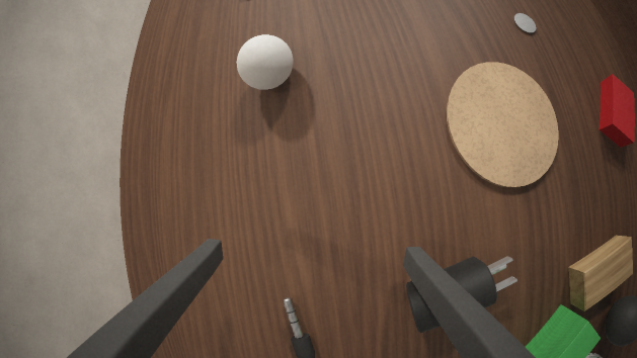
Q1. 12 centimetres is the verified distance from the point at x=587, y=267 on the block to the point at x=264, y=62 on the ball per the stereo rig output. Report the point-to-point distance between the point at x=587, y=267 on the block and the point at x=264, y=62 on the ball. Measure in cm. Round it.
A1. 12

